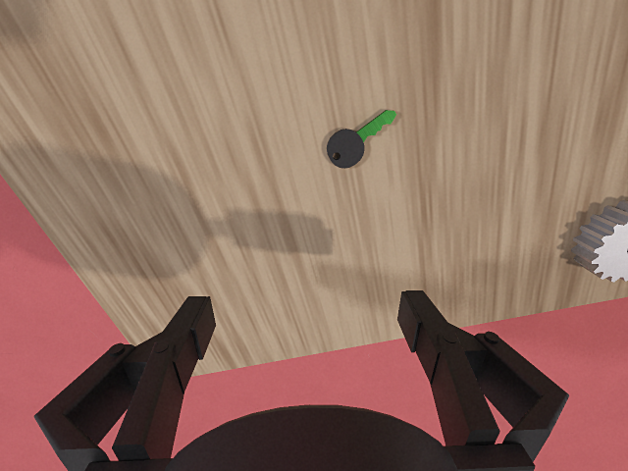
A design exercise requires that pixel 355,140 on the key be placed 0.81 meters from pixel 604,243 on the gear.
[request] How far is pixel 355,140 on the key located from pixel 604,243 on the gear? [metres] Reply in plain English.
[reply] Taking depth into account, pixel 355,140 on the key and pixel 604,243 on the gear are 0.156 meters apart.
